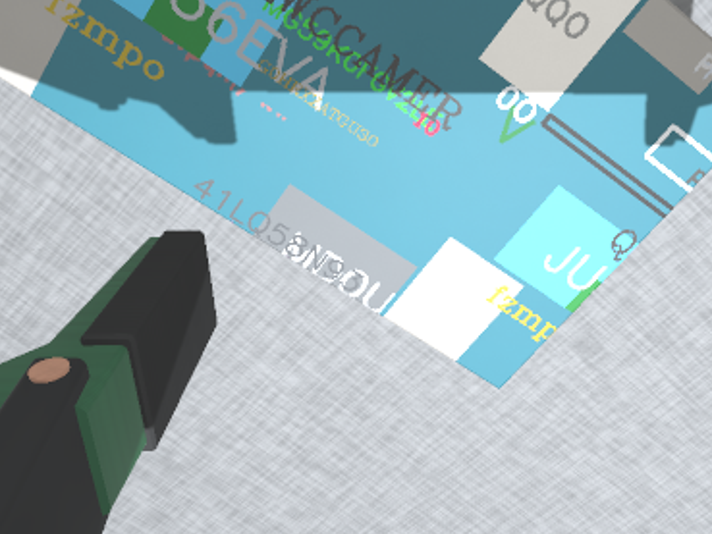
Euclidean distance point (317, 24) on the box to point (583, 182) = 82 mm
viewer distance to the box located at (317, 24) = 177 mm
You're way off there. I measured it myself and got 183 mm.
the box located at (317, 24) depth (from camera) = 183 mm
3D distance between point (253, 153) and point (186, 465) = 215 mm
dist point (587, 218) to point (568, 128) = 28 mm
